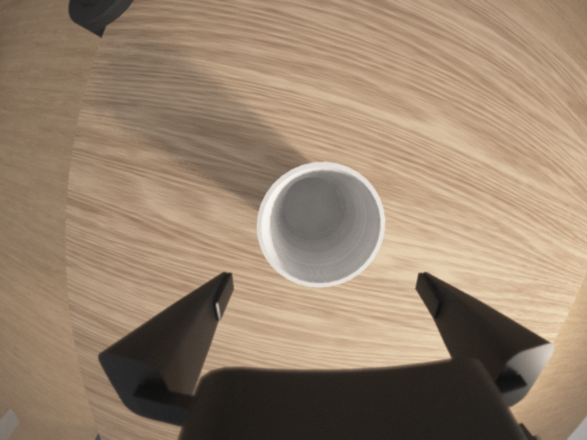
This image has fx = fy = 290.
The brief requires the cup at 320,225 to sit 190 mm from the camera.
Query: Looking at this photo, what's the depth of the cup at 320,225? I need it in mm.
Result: 255 mm
